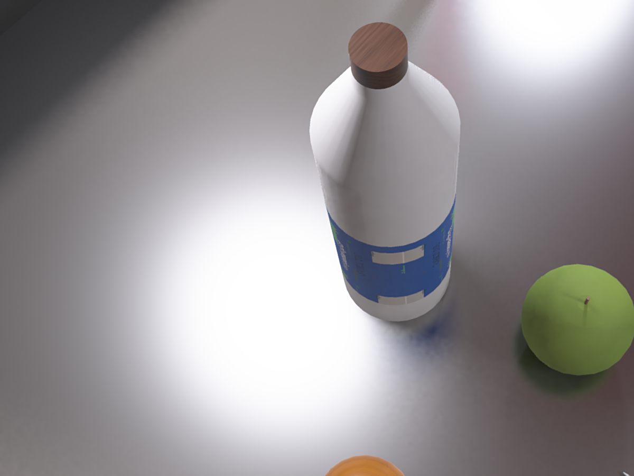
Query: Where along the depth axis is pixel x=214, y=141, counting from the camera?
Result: 79.8 cm
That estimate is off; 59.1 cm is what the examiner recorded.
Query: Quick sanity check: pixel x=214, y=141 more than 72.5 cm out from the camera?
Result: nope
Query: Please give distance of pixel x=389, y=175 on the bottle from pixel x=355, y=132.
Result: 2.3 cm
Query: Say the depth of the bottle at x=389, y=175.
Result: 36.5 cm
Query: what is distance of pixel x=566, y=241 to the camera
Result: 53.6 cm
